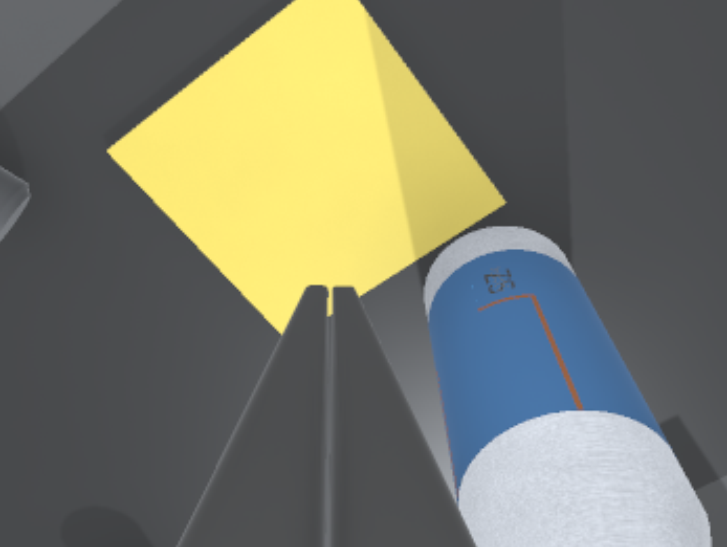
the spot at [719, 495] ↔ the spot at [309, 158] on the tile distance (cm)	19.6
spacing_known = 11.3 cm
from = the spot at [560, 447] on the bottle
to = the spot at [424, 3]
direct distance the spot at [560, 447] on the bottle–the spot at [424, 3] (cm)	11.3
